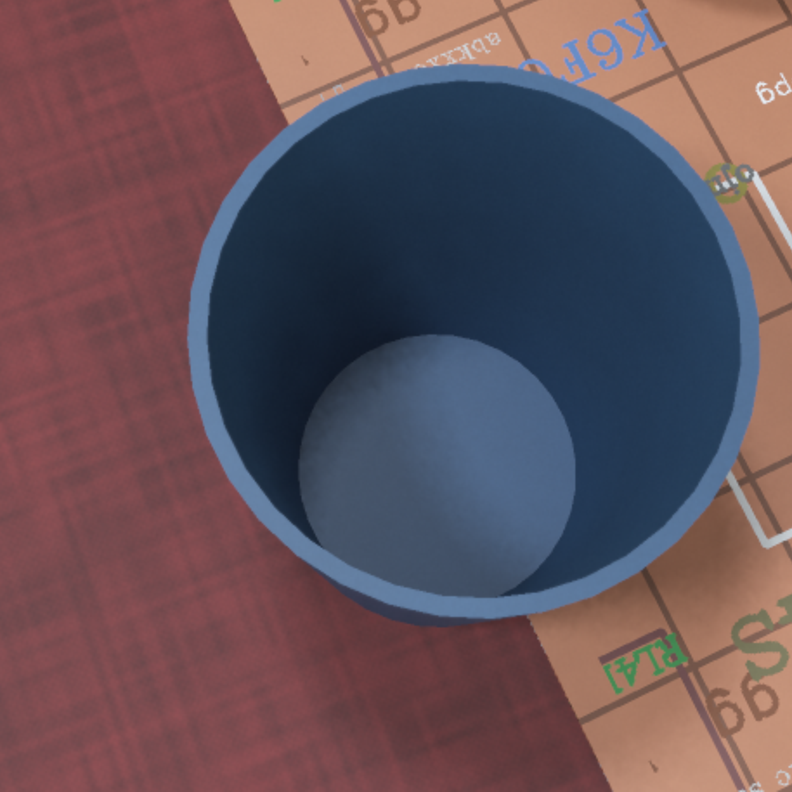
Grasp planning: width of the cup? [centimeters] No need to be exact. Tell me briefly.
My estimate is 9 cm.
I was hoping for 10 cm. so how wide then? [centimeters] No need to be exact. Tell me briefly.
9 cm or so.
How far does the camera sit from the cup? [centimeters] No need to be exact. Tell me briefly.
About 44 cm from the camera.
